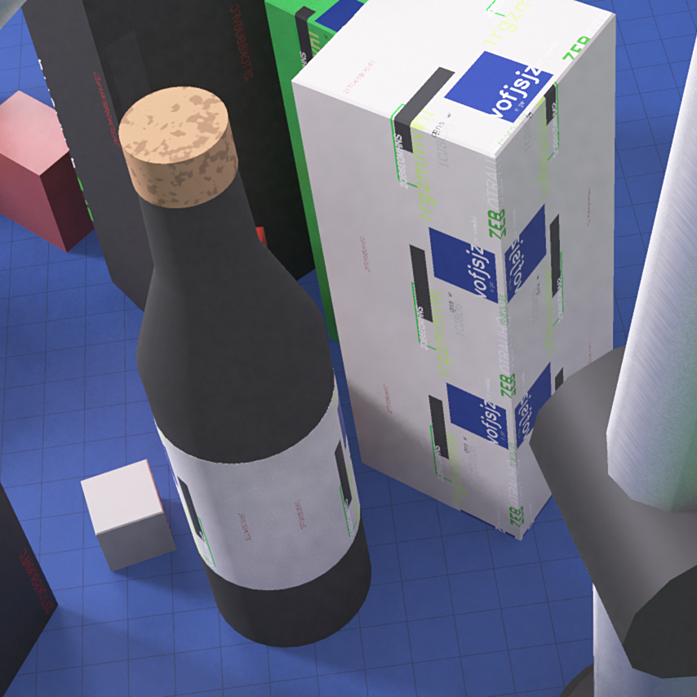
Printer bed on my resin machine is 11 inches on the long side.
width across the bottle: 2 inches.
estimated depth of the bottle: 20 inches.
